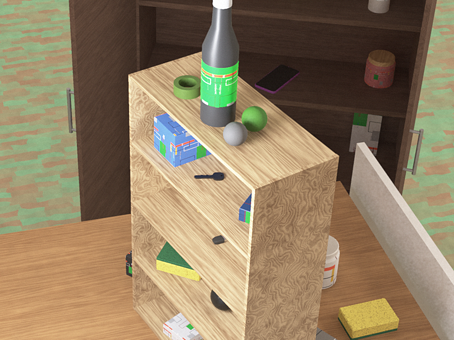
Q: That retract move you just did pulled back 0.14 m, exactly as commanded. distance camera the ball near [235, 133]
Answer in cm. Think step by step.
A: True size ≈ 3.9 cm
Edges: (223, 133), (247, 133)
Size in the image = 247 − 223 = 24 px
Focal length ≈ 1040 px
Distance = focal length × true size ÷ size in the image = 1040 × 3.9 ÷ 24 = 169.0 cm
